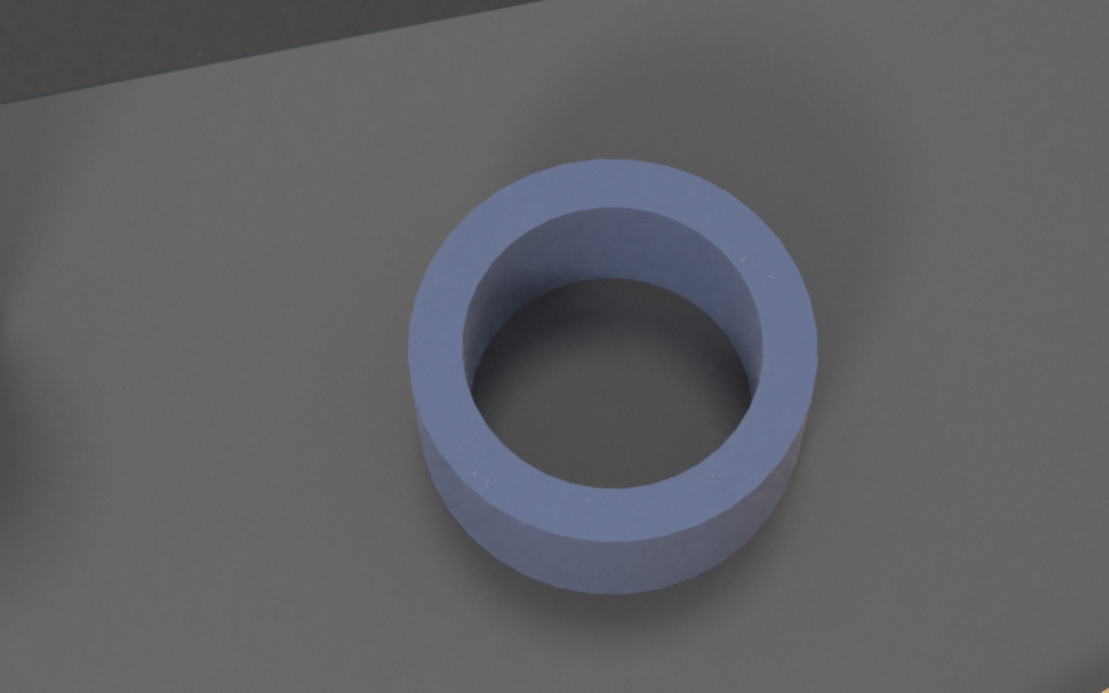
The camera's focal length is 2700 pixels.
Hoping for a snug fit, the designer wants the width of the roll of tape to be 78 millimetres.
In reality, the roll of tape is 101 millimetres wide.
